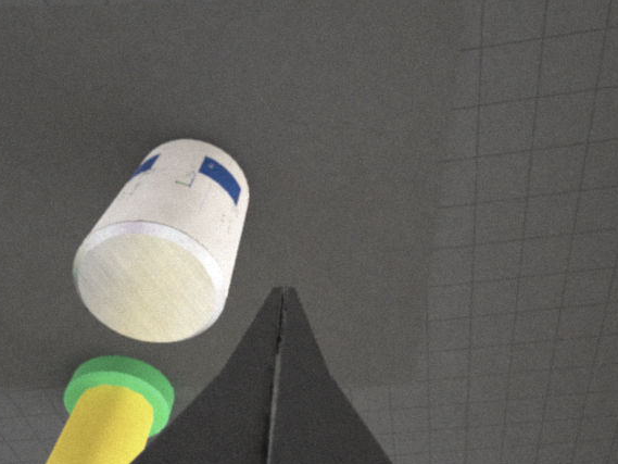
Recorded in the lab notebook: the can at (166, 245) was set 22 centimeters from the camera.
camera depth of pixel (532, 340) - 40.5 centimeters.
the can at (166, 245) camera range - 22 centimeters.
